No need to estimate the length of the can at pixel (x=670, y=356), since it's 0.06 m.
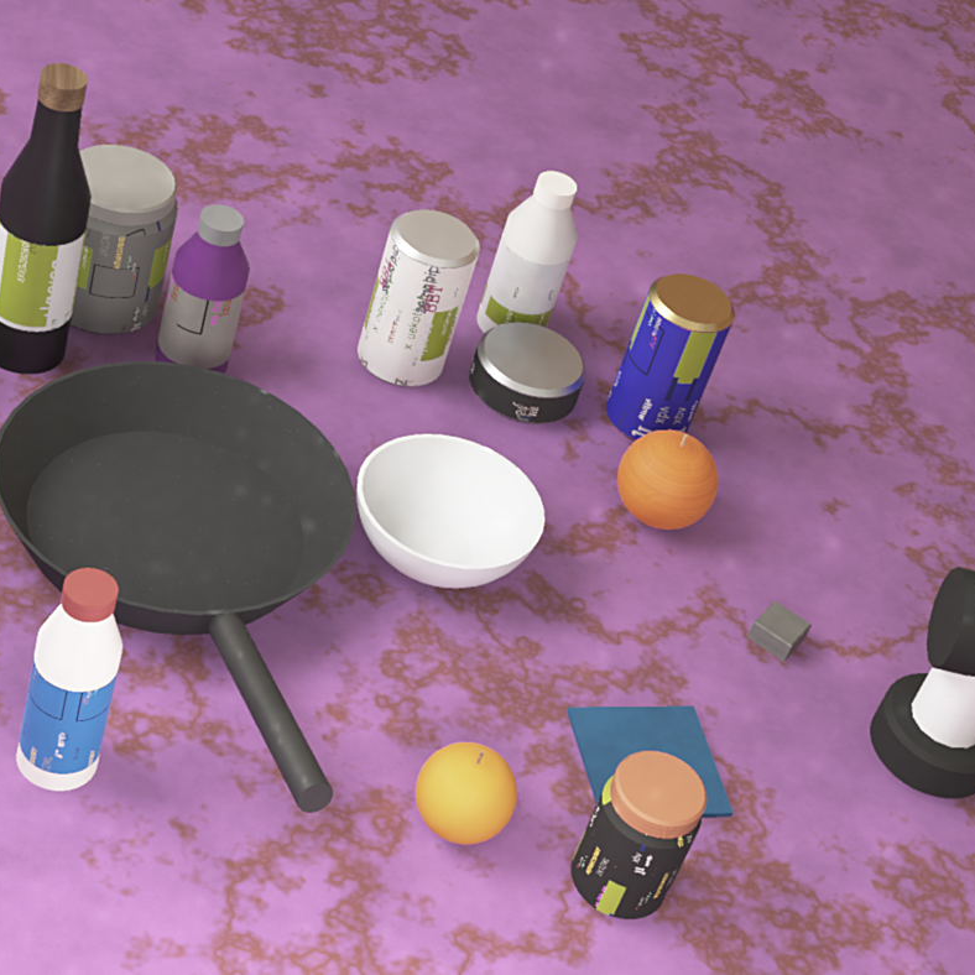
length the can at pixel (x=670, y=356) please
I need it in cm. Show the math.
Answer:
Actual size ≈ 6.0 cm (your figure)
There's nothing to calculate: the length is 6.0 cm.
